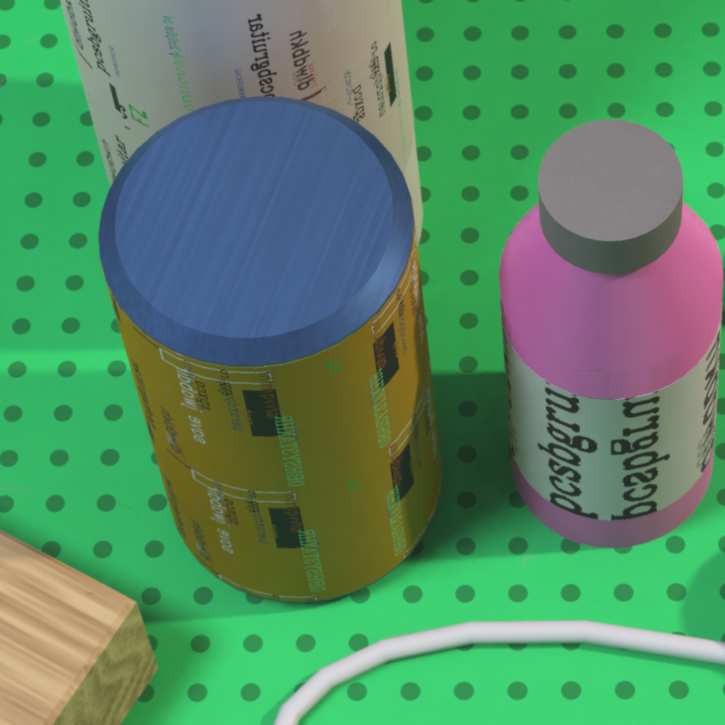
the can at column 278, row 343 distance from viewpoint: 62 cm.
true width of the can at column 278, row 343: 6.5 cm.
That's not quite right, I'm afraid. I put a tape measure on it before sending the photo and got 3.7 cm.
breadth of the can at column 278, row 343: 3.7 cm.
